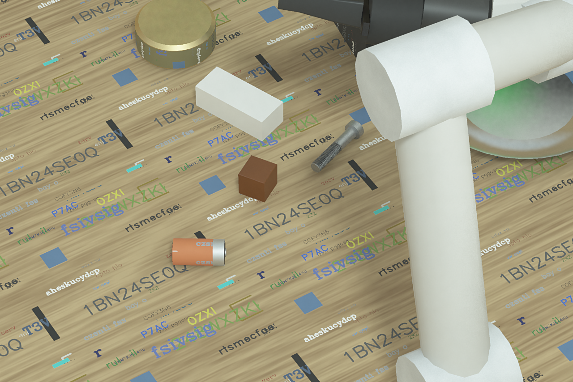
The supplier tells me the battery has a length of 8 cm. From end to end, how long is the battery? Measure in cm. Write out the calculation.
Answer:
True size = 8.0 cm (from the question)
So the length is 8.0 cm.
